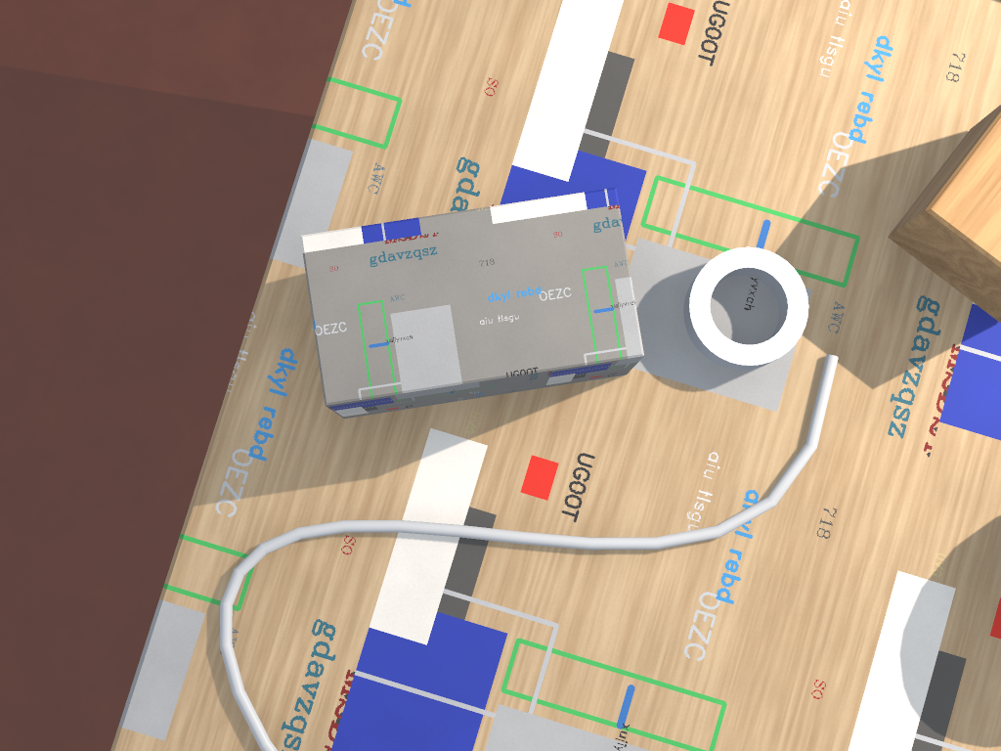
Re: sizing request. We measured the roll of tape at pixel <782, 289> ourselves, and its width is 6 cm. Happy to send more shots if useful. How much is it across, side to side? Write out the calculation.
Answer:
Physical size ≈ 6.0 cm (as stated)
So the width is 6.0 cm.
